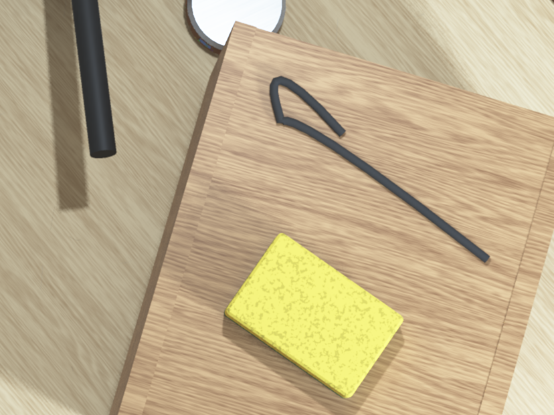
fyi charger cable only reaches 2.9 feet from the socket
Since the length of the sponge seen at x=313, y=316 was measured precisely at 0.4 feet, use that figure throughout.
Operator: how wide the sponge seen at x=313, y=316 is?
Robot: 0.3 feet.
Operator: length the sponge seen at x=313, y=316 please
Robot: 0.4 feet.
